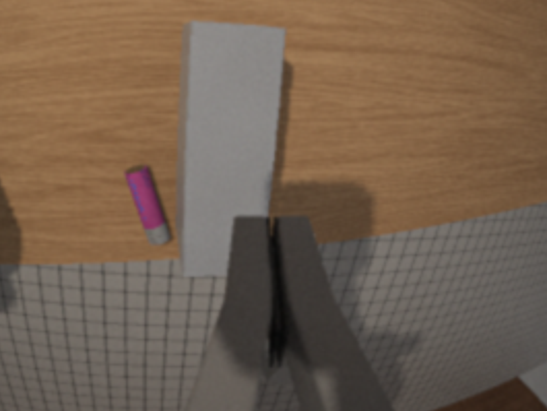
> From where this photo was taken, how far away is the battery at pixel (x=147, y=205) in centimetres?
22.3 centimetres
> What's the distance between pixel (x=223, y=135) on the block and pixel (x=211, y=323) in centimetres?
17.4 centimetres
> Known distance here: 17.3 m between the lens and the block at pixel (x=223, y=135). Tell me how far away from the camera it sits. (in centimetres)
That 17.3 m doesn't fit this picture. I'd estimate 17.3 centimetres.
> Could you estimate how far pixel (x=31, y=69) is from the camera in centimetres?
18.3 centimetres
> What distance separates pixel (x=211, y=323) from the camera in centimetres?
29.3 centimetres
